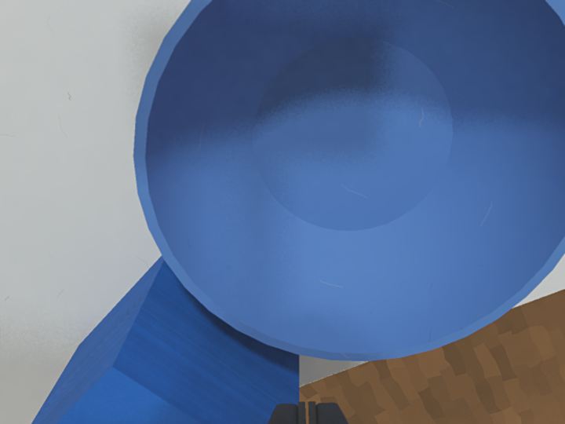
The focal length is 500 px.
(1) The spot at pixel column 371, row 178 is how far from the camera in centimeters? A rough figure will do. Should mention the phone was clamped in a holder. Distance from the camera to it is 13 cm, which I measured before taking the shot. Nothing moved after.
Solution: 13
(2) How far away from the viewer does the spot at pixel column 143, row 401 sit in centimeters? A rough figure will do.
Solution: 10
